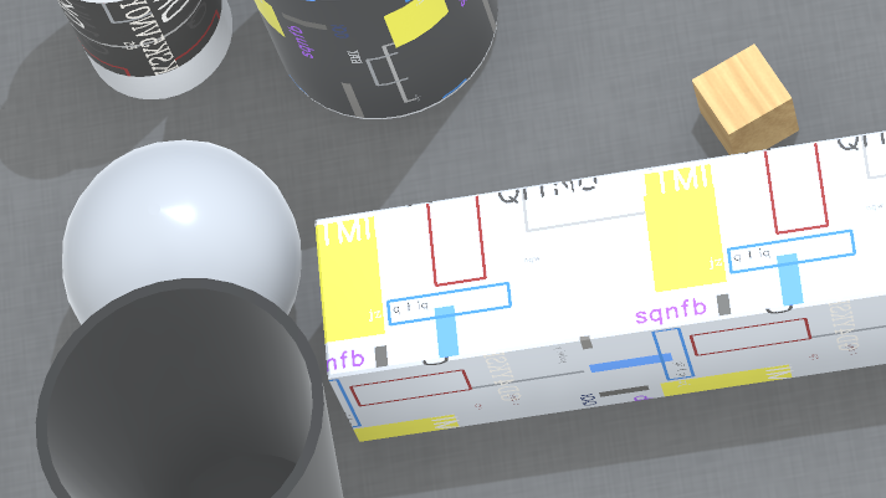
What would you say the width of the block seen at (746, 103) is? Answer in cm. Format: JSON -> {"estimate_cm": 2.3}
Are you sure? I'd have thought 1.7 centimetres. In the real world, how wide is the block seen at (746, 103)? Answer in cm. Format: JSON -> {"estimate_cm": 2.3}
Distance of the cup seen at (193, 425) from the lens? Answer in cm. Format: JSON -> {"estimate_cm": 117.4}
